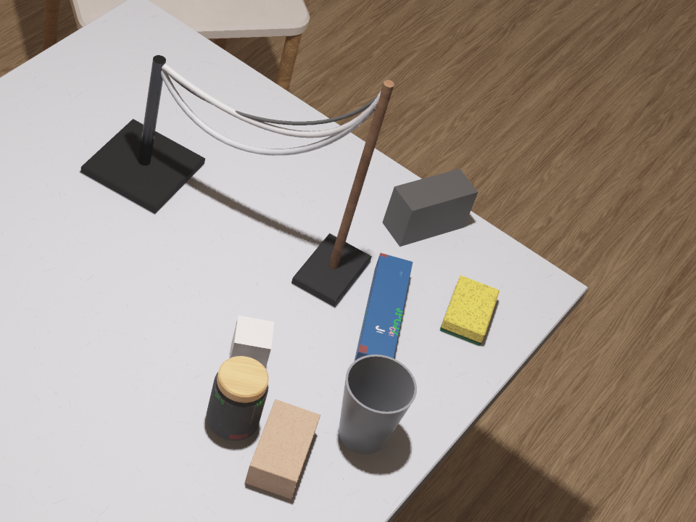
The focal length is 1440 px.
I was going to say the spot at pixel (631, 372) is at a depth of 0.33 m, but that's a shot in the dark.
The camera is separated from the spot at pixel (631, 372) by 2.92 m.
